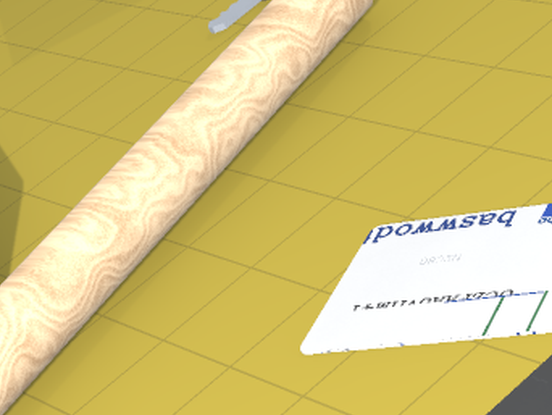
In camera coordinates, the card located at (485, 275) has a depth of 561 millimeters.
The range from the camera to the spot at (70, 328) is 617 millimeters.
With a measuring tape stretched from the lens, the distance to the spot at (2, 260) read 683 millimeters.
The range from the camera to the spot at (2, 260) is 683 millimeters.
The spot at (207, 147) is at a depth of 650 millimeters.
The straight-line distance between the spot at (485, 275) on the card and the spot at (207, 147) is 125 millimeters.
